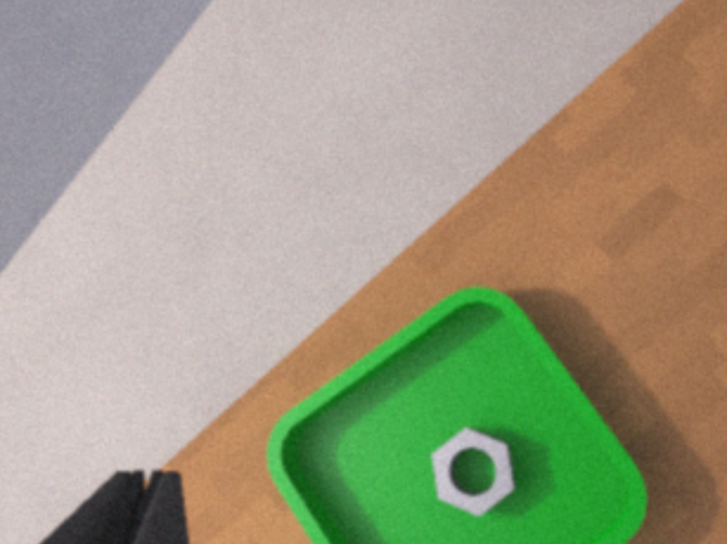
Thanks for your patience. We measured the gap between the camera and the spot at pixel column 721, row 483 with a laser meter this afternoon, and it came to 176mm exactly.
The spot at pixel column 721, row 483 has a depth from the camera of 176mm.
